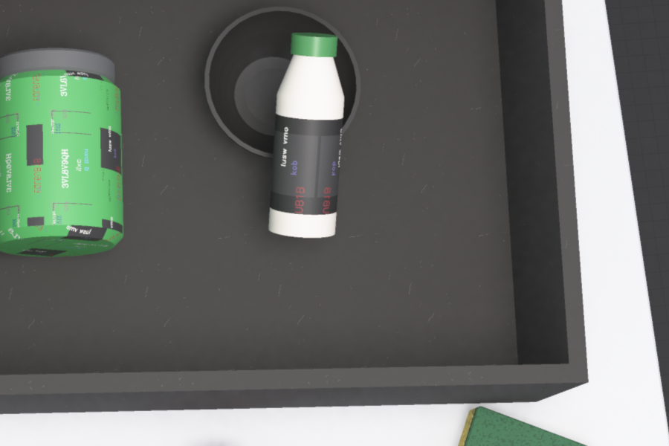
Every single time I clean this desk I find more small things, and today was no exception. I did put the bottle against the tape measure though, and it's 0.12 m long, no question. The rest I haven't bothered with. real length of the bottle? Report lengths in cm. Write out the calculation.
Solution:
Real size = 12.0 cm (from the question)
So the length is 12.0 cm.
